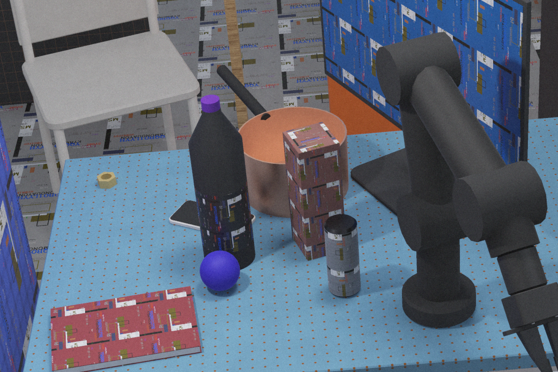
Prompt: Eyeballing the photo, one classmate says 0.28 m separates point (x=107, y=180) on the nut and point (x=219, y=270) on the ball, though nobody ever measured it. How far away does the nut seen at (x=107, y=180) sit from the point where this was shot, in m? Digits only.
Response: 2.47

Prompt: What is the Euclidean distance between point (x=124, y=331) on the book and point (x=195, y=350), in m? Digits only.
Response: 0.13

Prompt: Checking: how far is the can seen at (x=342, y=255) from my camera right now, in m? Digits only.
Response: 2.09

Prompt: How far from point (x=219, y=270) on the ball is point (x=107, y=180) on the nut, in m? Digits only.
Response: 0.42

